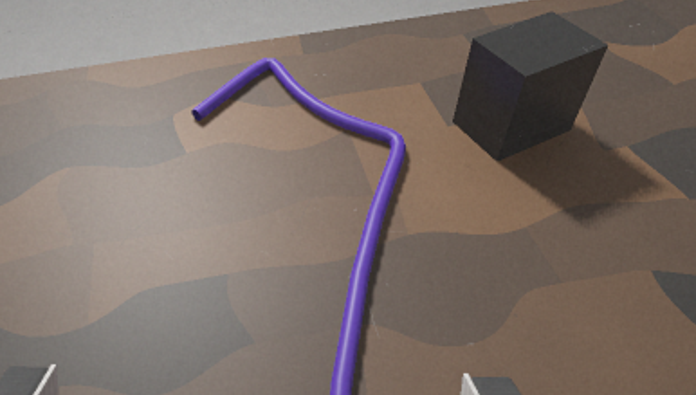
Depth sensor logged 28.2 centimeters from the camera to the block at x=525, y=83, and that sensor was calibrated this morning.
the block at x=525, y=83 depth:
28.2 centimeters.
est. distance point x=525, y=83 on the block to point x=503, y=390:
15 centimeters.
